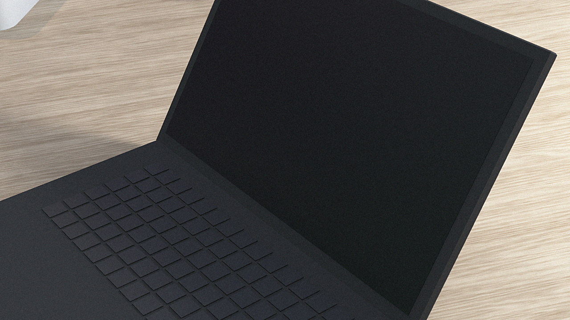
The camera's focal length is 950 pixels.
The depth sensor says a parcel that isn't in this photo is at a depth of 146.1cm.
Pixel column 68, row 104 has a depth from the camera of 95.3cm.
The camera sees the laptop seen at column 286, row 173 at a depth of 74cm.
